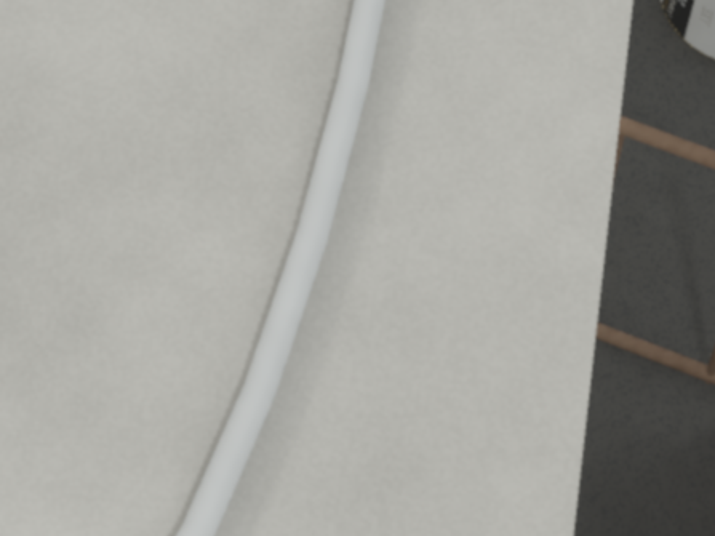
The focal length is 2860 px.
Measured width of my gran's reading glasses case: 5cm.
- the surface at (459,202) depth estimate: 39cm.
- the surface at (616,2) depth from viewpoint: 40cm.
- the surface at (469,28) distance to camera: 40cm.
